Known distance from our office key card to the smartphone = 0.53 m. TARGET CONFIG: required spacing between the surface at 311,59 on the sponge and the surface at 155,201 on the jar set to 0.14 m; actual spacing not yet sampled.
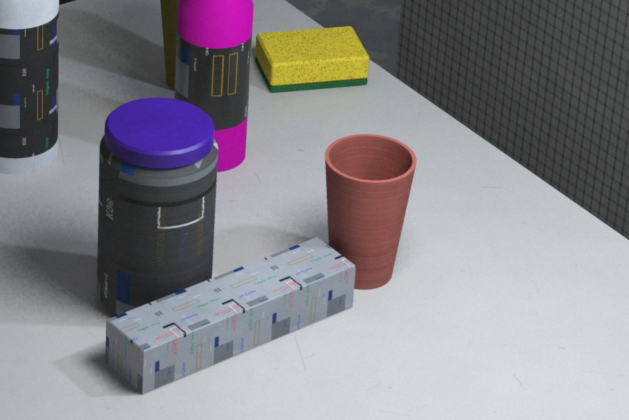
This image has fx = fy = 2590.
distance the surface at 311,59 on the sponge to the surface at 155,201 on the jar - 0.39 m
